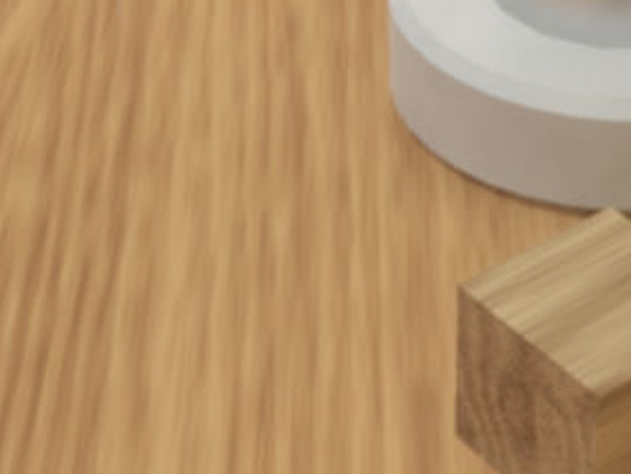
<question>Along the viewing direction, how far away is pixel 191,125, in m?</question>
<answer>0.5 m</answer>
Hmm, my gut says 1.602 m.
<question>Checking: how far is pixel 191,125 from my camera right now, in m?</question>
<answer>0.5 m</answer>
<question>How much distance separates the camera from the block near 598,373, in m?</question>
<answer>0.353 m</answer>
